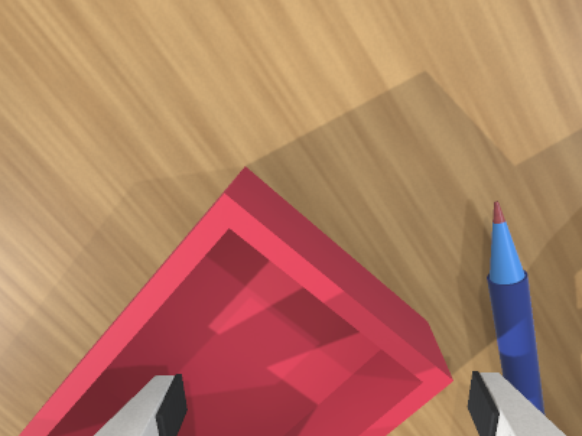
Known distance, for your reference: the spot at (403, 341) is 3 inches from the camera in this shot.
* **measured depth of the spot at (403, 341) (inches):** 3
